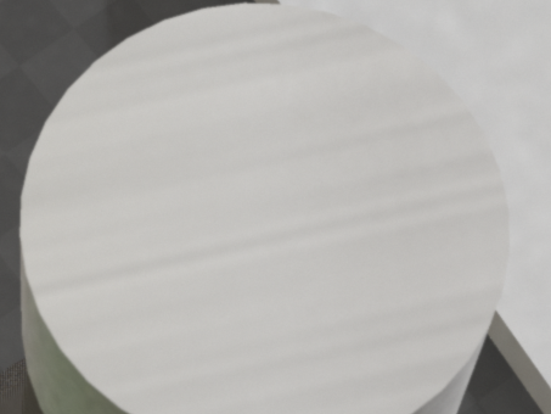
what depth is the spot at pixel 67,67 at The depth is 445 millimetres.
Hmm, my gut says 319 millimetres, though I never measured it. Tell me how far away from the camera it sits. Maybe 445 millimetres.
